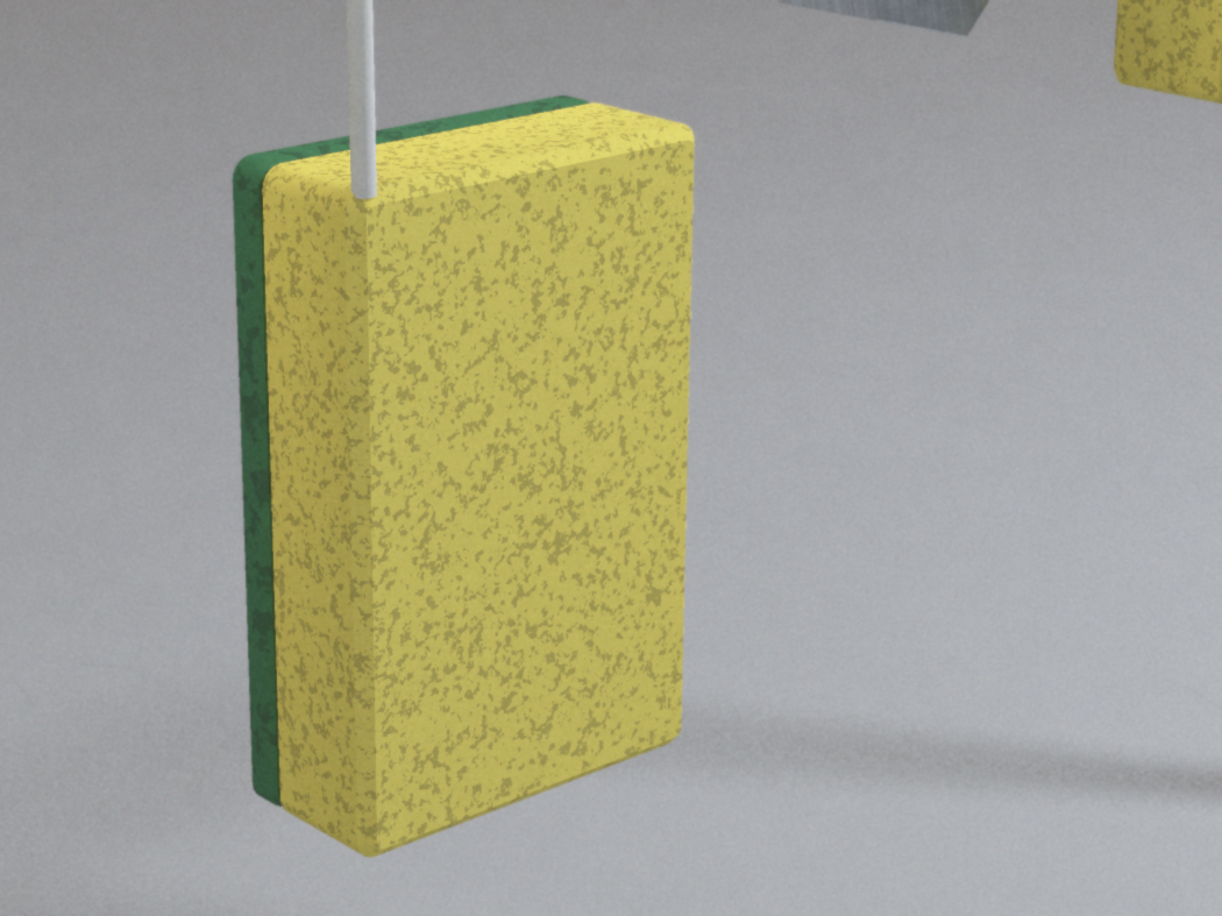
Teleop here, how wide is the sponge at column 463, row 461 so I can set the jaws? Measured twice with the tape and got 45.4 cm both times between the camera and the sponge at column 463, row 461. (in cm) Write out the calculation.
Distance from the camera = 45.4 cm, as given
Opposite edges: (242, 483), (685, 469)
Size in pixels = √((685 - 242)² + (483 - 469)²) = 443 px
Focal length ≈ 2860 px
True size = distance from the camera · size in pixels / focal length = 45.4 · 443 / 2860 = 7.0 cm
